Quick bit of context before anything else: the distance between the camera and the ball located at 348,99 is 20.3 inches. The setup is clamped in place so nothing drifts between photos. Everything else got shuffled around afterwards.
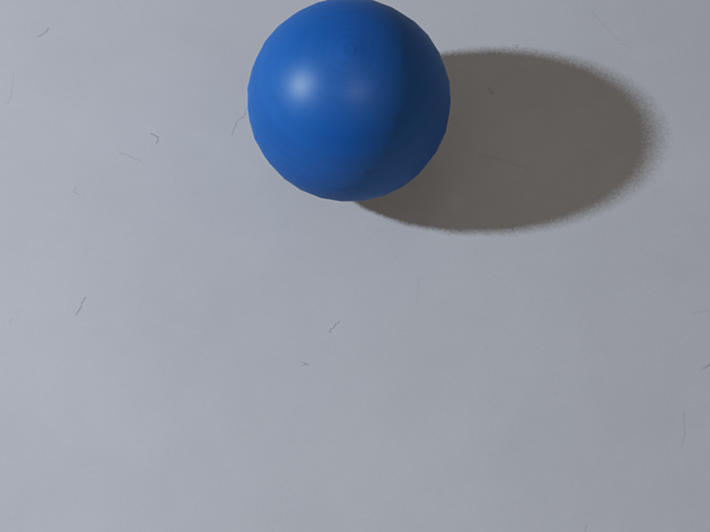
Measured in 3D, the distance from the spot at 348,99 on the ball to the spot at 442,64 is 1.4 inches.
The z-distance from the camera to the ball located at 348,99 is 20.3 inches.
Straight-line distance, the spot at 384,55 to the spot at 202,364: 4 inches.
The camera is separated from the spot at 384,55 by 20.4 inches.
